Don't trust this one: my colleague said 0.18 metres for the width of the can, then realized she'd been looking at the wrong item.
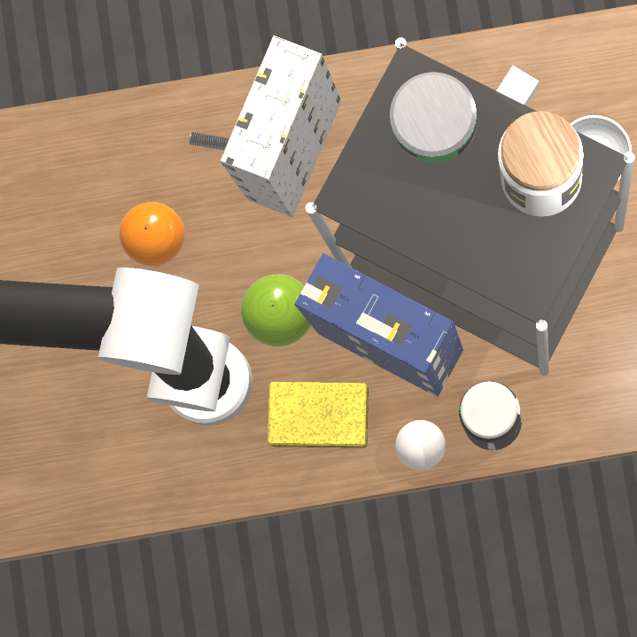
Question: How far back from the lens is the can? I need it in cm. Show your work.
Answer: True size ≈ 8.3 cm
Edge pixels: (392, 125), (475, 109)
Size in pixels = √((475 - 392)² + (125 - 109)²) = 85 px
Focal length ≈ 2030 px
Depth = focal length × true size / size in pixels = 2030 × 8.3 / 85 = 198.2 cm
